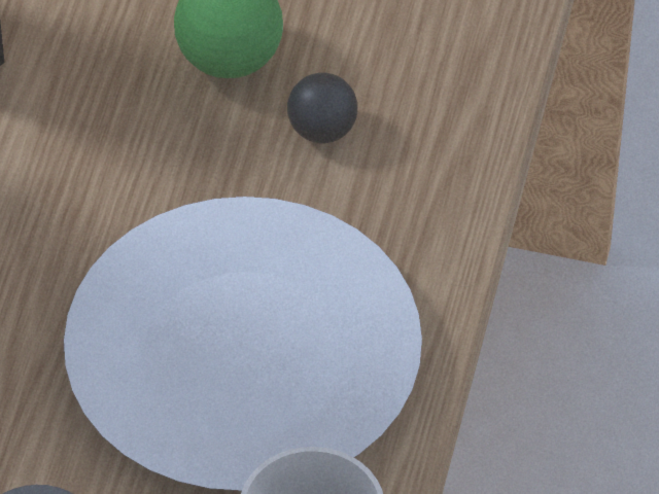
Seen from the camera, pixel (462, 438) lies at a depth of 299 cm.
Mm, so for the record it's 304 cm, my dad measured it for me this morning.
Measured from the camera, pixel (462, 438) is 304 cm away.
